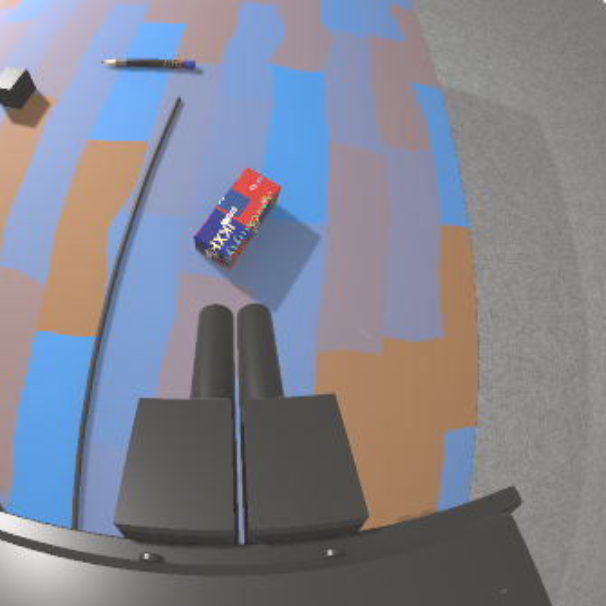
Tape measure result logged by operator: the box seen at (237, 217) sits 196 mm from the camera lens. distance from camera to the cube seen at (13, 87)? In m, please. 0.18 meters
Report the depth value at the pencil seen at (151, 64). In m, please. 0.226 meters
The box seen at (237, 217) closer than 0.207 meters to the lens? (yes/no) yes
